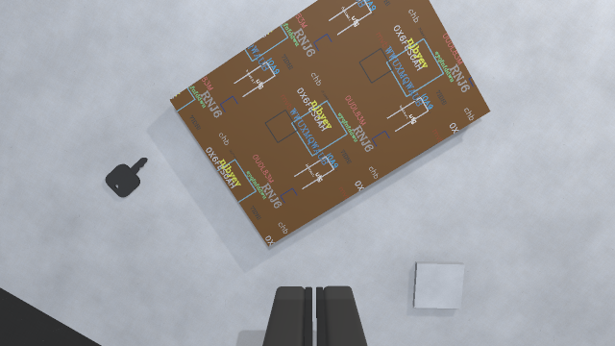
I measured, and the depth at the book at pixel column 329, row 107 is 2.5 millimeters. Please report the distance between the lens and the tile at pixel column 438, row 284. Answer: 375 millimeters.
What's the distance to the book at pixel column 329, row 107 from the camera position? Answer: Roughly 337 millimeters. The 2.5 millimeters figure must have the wrong number or unit.
